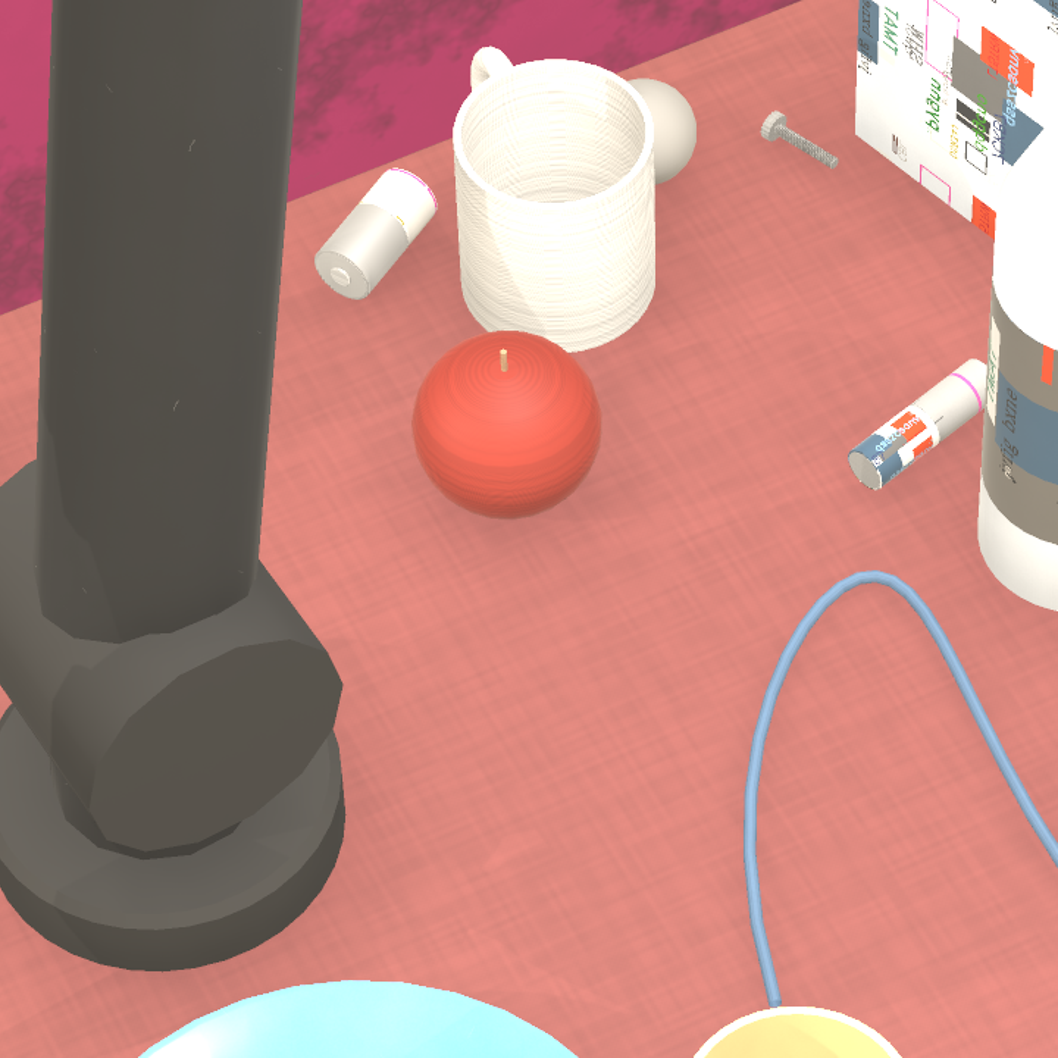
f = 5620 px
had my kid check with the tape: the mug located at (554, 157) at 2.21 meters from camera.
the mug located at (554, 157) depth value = 2.21 meters
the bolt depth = 2.24 meters
